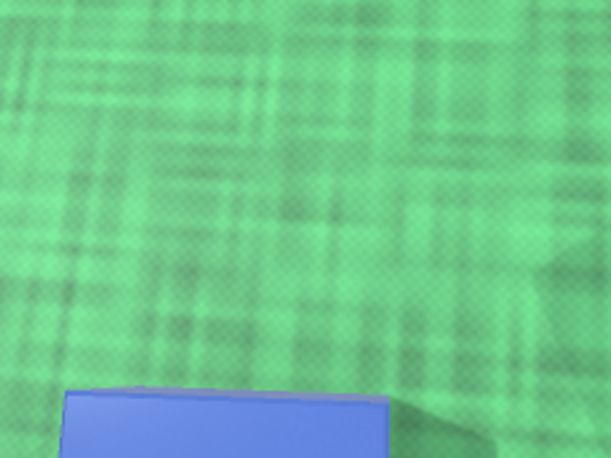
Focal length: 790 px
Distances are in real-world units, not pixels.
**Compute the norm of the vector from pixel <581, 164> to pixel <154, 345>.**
approx 103 millimeters

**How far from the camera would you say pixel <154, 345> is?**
179 millimeters, roughly.

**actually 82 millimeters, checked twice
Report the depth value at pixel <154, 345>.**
Based on your figure, 82 millimeters.

